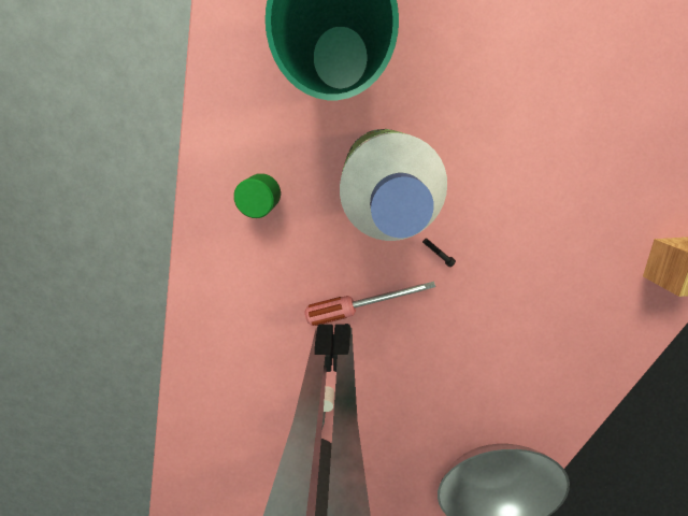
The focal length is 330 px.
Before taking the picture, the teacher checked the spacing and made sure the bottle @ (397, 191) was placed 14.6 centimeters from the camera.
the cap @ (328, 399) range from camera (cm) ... 35.1
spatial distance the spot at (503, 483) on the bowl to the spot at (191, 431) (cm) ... 39.7
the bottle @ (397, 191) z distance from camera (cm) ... 14.6
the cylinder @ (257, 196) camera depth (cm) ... 25.5
